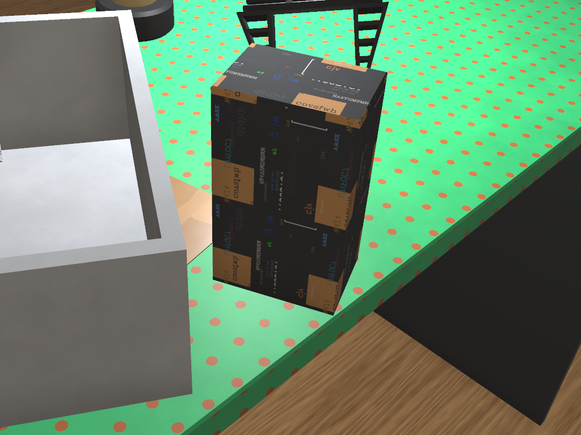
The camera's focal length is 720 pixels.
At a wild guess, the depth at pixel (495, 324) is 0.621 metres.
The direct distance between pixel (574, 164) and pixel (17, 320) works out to 1.056 metres.
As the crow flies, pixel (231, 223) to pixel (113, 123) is 0.215 metres.
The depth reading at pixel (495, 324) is 1.504 metres.
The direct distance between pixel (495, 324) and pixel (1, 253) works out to 1.181 metres.
